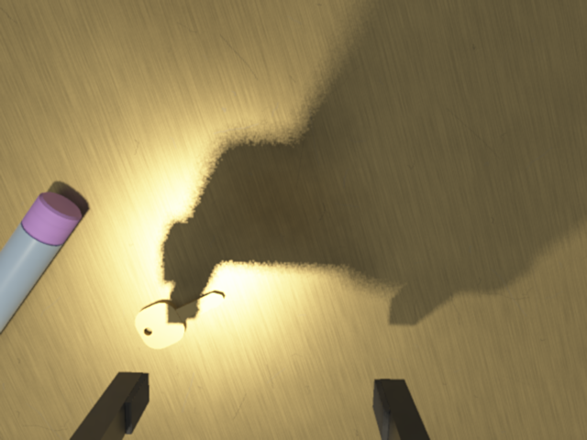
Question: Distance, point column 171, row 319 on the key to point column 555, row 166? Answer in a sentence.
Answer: It comes to 6.8 in.

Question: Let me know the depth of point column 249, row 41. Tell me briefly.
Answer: 7.9 in, roughly.

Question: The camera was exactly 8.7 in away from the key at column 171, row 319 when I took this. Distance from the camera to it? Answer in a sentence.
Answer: The depth is 8.7 in.

